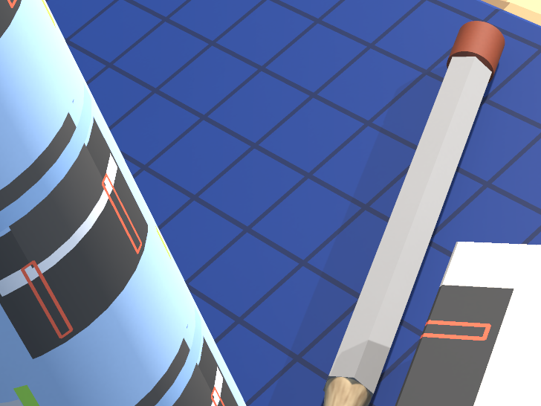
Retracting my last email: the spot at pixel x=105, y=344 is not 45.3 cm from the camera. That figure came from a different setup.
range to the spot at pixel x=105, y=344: 36.2 cm
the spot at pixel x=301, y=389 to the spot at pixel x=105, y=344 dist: 7 cm
